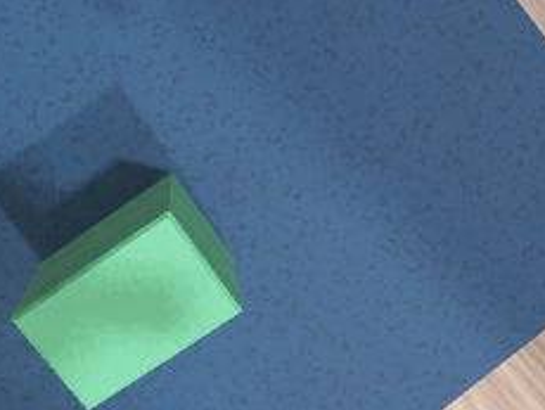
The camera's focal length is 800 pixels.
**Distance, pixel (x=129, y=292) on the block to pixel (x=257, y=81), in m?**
0.067

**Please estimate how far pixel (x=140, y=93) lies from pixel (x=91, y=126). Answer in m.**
0.016

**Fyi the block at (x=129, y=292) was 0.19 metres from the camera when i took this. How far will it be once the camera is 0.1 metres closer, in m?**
0.09

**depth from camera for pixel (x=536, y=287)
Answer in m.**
0.249

